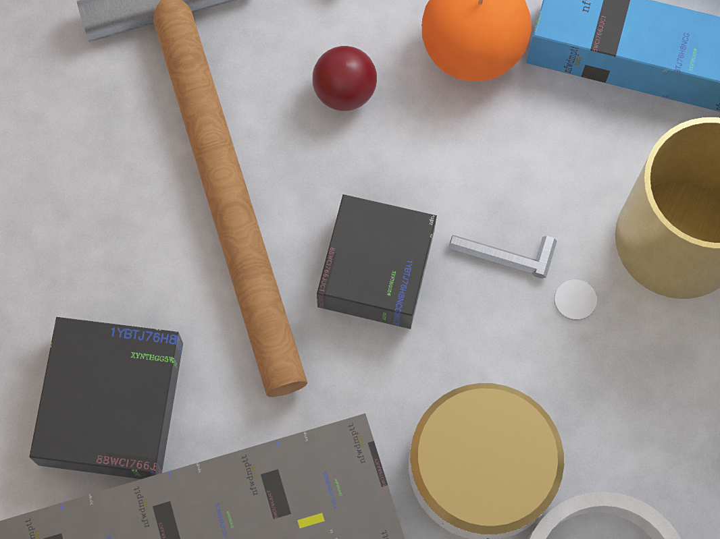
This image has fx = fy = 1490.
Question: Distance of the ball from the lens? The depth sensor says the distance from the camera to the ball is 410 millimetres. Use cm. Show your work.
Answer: Distance ≈ 41.0 cm, as given
No estimate is needed, so the answer is 41.0 cm.
